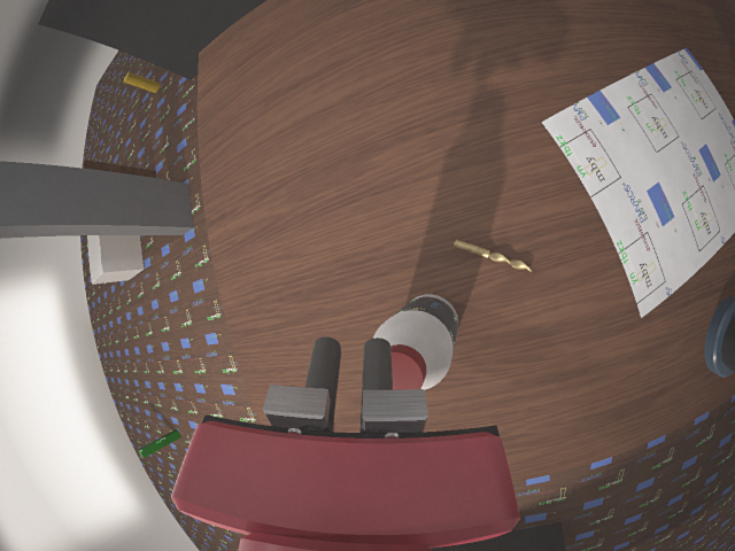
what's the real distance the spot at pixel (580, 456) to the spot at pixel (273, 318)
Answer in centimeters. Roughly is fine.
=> 39
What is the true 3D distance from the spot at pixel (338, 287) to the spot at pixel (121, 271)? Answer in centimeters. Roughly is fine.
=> 223
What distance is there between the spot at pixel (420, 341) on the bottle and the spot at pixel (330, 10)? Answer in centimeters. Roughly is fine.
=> 41
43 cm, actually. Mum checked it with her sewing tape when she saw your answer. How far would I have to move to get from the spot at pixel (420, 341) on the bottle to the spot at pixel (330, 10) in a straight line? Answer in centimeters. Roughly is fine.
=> 43
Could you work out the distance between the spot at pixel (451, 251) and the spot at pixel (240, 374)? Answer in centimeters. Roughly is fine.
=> 163
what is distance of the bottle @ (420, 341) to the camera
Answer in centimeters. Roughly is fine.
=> 17
